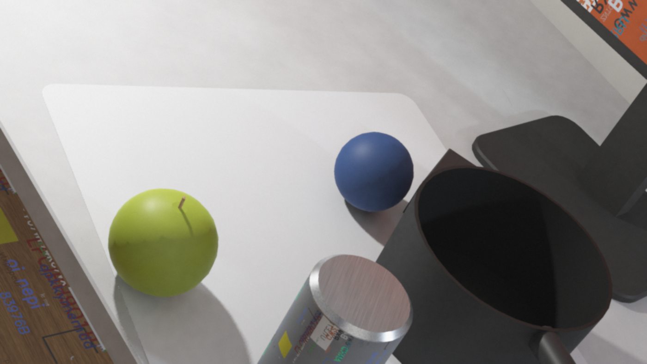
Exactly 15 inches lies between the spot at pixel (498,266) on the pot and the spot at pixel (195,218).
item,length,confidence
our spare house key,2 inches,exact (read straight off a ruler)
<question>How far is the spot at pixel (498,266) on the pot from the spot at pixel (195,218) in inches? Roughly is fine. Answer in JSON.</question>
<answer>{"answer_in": 15}</answer>
